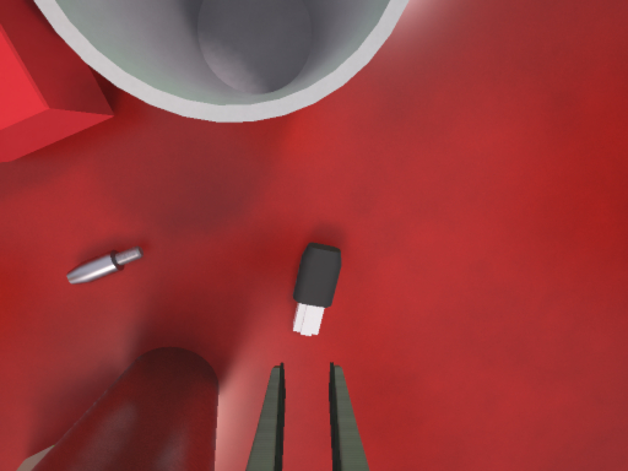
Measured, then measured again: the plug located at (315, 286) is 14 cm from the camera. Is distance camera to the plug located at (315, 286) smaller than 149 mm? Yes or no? yes
